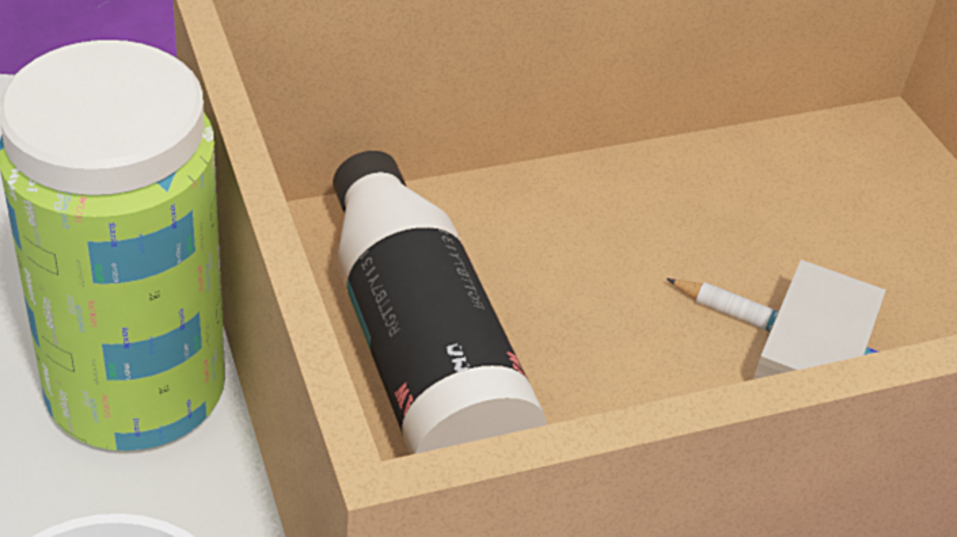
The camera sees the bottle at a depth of 0.533 metres.
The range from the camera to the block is 0.575 metres.
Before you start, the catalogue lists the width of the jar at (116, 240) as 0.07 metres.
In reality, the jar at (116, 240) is 0.07 metres wide.
